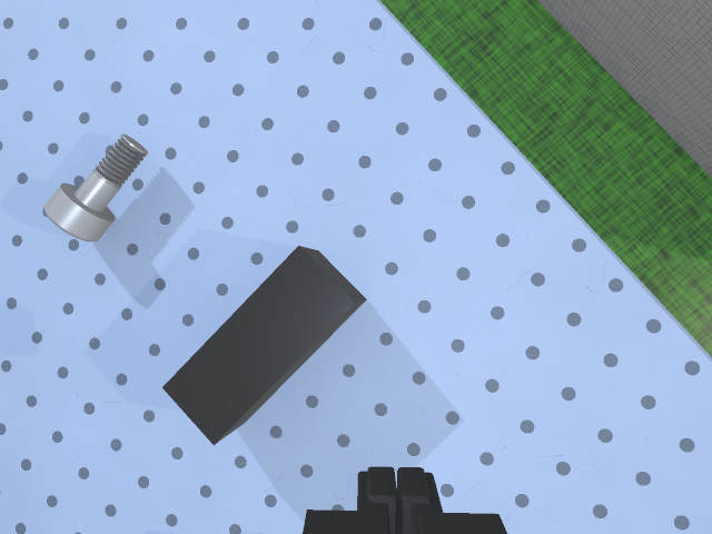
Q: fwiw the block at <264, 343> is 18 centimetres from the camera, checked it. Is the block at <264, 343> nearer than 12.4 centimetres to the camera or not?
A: Nope.
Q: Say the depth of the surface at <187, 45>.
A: 21.9 centimetres.
